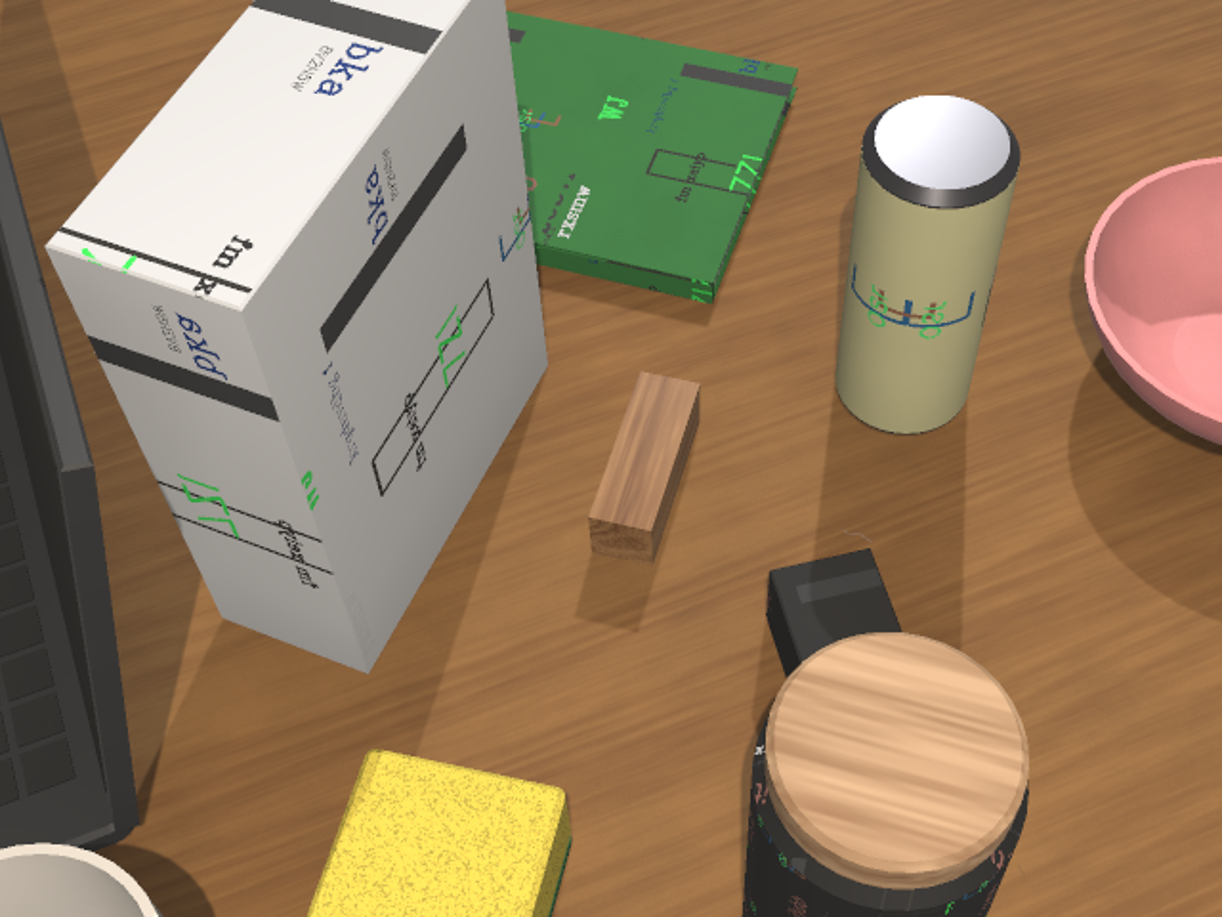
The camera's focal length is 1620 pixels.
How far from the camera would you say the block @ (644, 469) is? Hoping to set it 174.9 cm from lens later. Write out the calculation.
Real size ≈ 7.4 cm
Endpoints: (615, 557), (674, 379)
Apparent size = √((674 - 615)² + (557 - 379)²) = 188 px
Depth = focal length · real size / apparent size = 1620 · 7.4 / 188 = 63.8 cm
